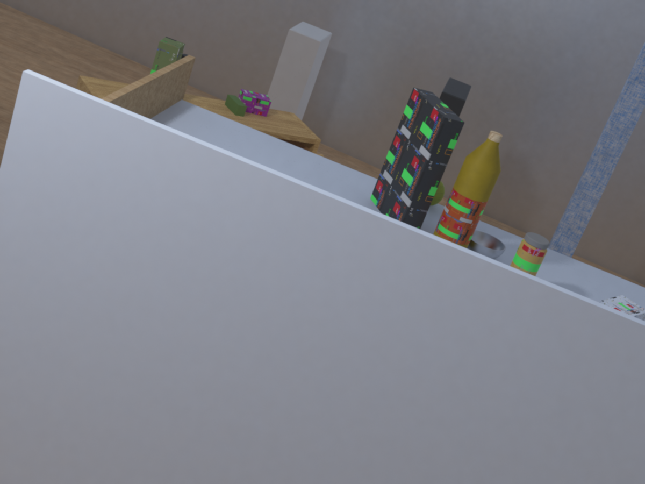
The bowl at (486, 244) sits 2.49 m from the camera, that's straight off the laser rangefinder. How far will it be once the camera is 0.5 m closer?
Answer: 1.99 m
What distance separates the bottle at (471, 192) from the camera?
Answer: ~2.32 m
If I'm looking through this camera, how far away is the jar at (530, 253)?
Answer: ~2.3 m
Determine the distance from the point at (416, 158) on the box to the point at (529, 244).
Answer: ~0.32 m
